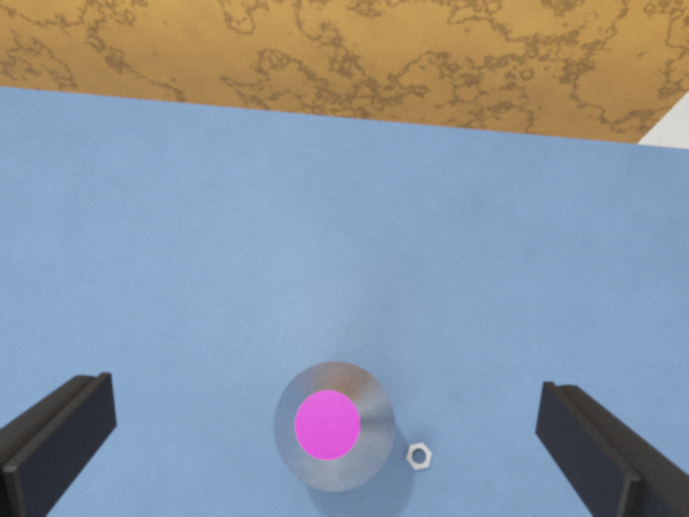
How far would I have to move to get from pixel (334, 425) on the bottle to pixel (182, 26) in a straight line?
About 644 millimetres.

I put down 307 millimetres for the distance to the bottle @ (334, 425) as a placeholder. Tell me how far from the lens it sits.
About 203 millimetres.

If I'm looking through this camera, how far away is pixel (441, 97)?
About 698 millimetres.

